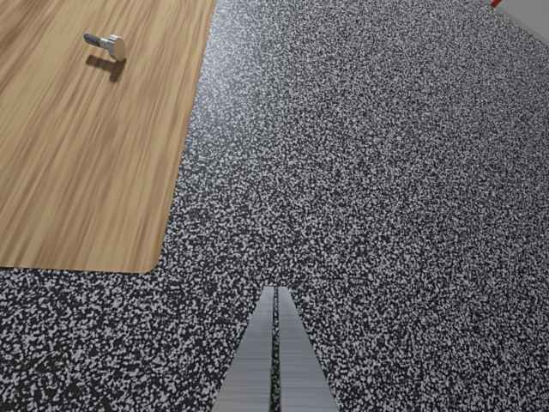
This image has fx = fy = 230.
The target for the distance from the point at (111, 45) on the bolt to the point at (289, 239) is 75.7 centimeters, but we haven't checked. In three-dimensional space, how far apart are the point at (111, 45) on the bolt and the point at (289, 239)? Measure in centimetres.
~22.4 centimeters
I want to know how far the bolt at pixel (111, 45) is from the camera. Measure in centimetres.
~19.4 centimeters
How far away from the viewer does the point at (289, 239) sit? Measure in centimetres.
~18.5 centimeters
